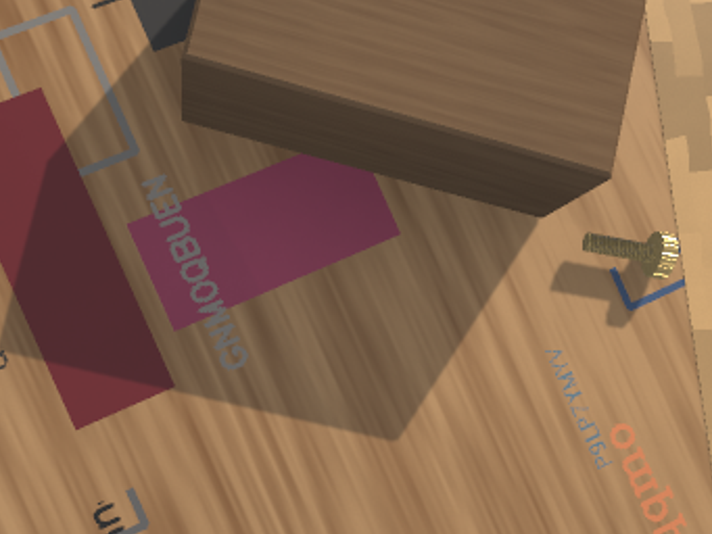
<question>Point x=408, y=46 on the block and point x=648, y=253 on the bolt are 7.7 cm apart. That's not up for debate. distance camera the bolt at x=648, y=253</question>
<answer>22 cm</answer>
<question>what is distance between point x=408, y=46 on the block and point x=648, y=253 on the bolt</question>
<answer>7.7 cm</answer>
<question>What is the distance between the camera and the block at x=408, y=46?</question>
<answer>18.4 cm</answer>
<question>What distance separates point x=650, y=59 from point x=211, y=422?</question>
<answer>13.5 cm</answer>
